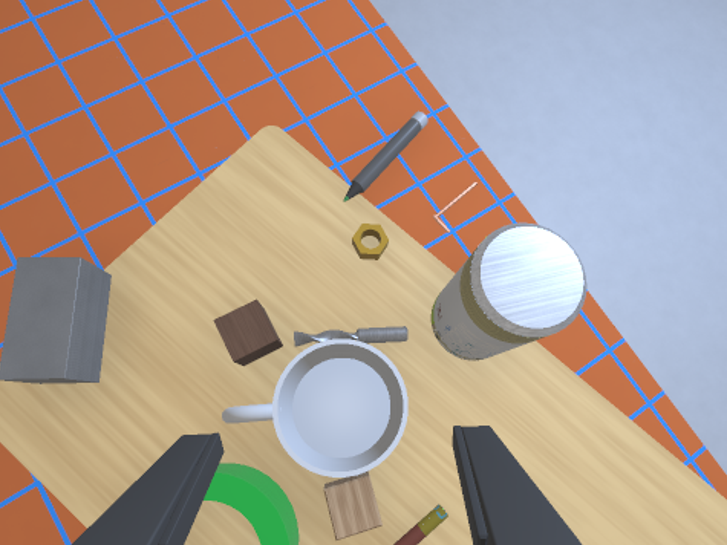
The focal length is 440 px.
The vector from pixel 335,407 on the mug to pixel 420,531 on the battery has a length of 0.105 m.
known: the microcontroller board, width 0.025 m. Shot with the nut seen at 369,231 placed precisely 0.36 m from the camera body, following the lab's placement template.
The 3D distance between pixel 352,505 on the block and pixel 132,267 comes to 0.246 m.
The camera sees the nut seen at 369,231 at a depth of 0.36 m.
